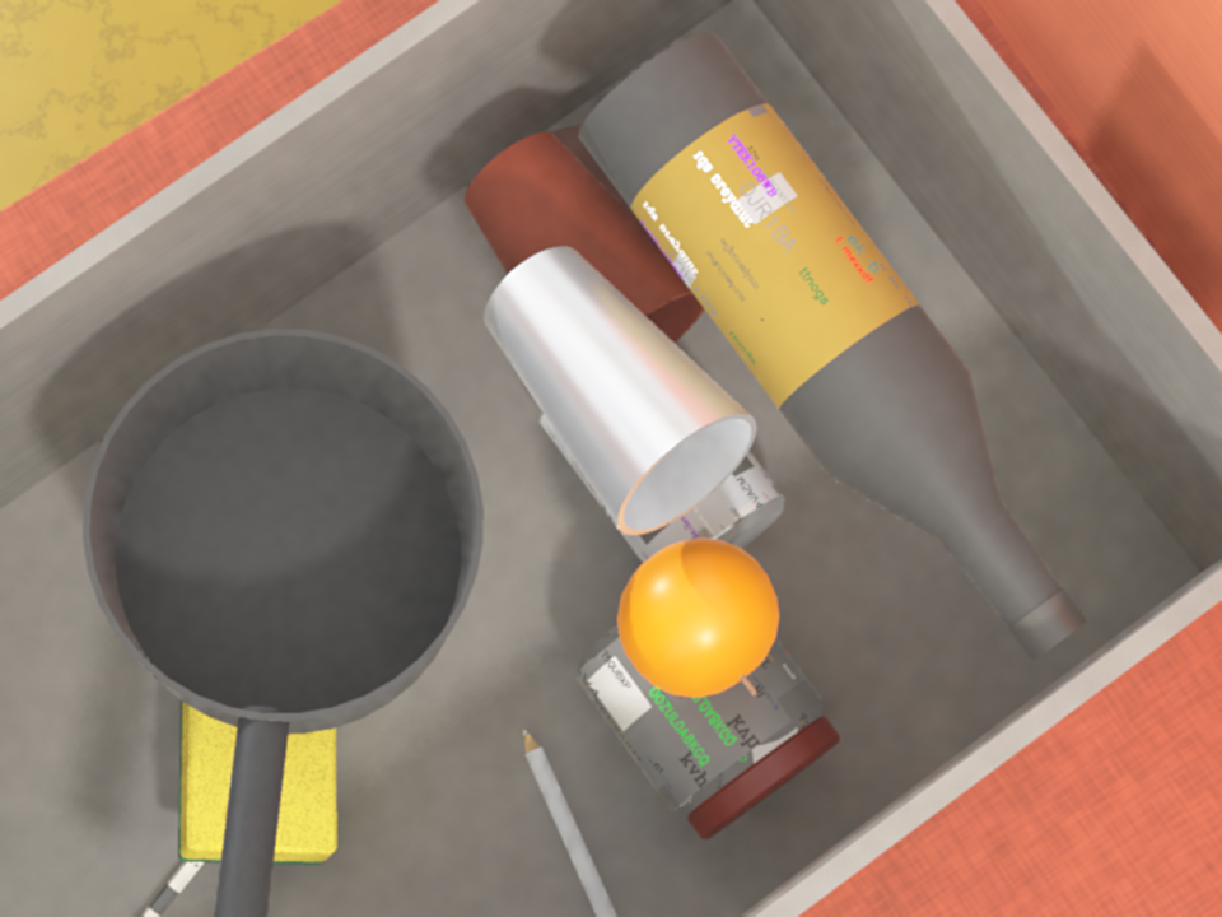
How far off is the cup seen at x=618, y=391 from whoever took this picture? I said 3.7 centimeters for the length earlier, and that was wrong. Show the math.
Real span ≈ 13.0 cm
Edges: (498, 285), (708, 495)
Span in pixels = √((708 - 498)² + (495 - 285)²) = 297 px
Focal length ≈ 2450 px
Distance = focal length · real span / span in pixels = 2450 · 13.0 / 297 = 107.2 cm
